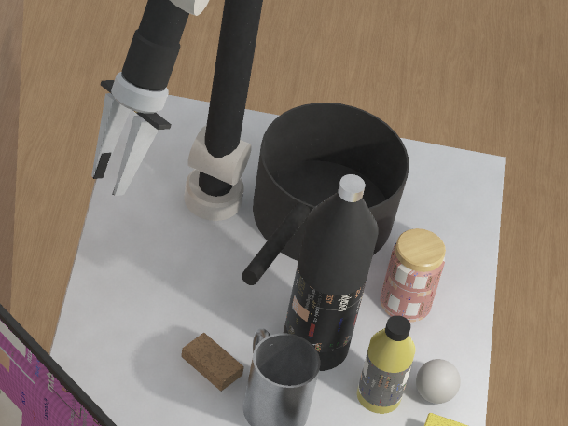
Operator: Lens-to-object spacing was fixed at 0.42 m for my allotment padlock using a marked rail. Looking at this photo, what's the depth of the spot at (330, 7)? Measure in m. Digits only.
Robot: 4.1
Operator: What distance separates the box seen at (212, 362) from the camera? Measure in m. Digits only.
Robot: 2.5
